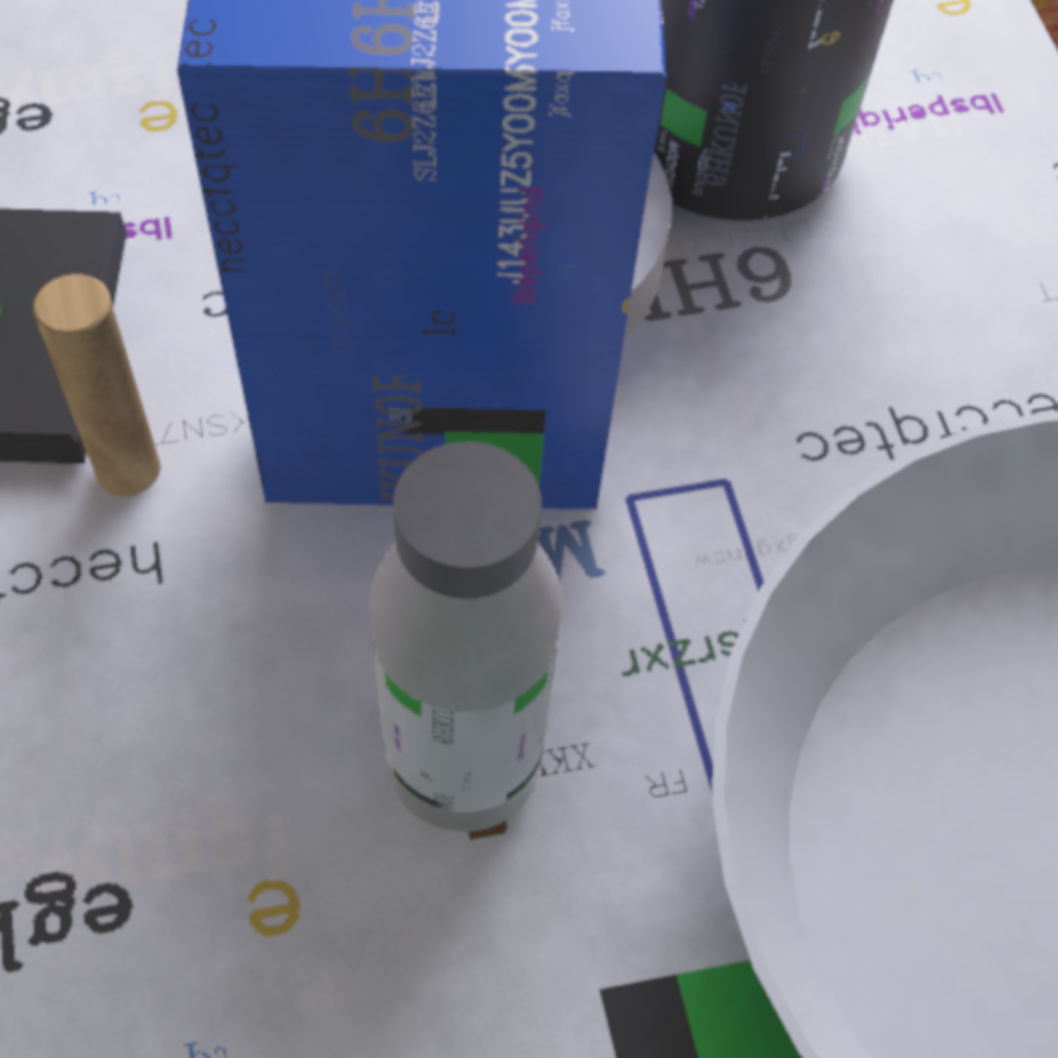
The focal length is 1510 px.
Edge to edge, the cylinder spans 20 mm.
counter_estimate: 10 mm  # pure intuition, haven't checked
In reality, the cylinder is 20 mm wide.
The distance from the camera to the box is 345 mm.
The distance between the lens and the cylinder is 413 mm.
